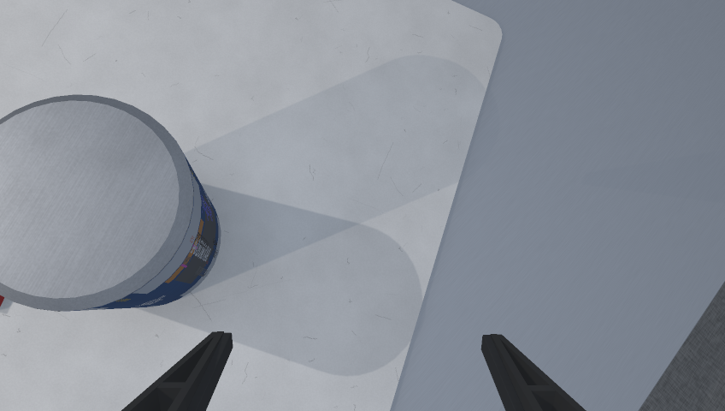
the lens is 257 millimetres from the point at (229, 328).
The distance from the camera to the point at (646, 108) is 346 millimetres.
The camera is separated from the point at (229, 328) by 257 millimetres.
